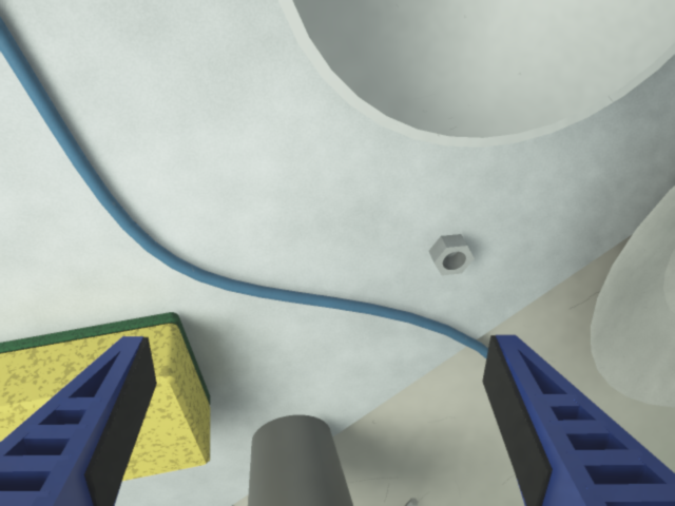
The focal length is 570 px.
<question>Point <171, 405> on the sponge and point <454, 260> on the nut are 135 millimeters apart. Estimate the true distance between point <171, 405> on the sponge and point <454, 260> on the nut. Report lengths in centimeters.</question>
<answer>13.5 centimeters</answer>
